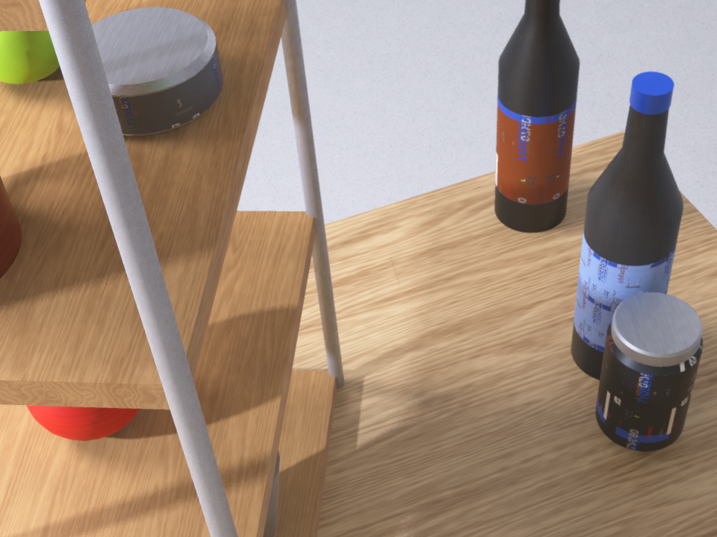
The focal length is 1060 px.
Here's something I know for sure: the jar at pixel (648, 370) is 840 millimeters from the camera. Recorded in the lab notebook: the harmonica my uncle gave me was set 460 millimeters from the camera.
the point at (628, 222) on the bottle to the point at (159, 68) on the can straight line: 419 millimeters.
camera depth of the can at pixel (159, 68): 582 millimeters.
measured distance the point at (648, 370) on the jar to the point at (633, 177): 153 millimeters.
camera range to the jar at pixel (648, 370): 840 millimeters.
